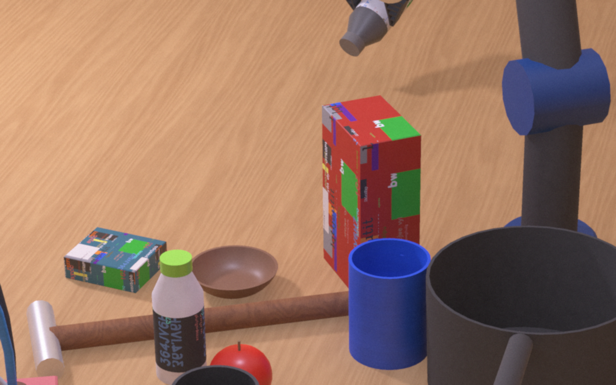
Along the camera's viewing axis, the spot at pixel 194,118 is 2.4m out.
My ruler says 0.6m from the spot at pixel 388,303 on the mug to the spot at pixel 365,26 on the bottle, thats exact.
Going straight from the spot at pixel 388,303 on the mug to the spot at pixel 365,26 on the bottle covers 0.6m.
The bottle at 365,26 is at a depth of 2.3m.
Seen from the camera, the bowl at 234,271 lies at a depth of 1.9m.
